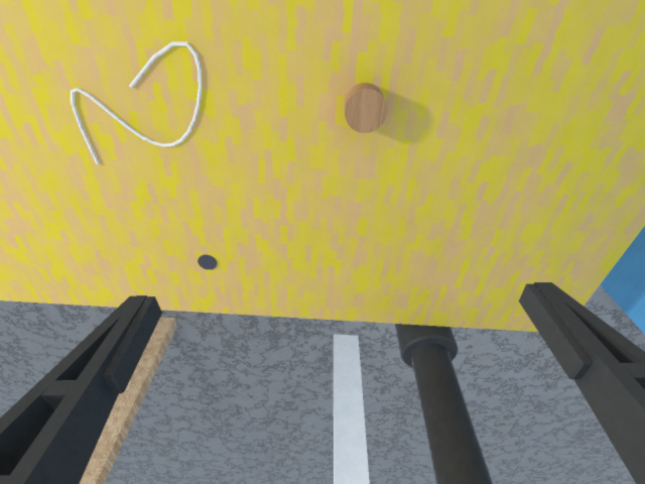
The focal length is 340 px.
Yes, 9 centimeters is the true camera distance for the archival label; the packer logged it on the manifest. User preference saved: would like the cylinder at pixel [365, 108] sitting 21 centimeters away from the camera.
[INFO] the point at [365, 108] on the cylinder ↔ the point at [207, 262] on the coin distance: 29 centimeters
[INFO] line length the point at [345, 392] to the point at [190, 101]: 163 centimeters
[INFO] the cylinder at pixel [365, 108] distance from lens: 31 centimeters
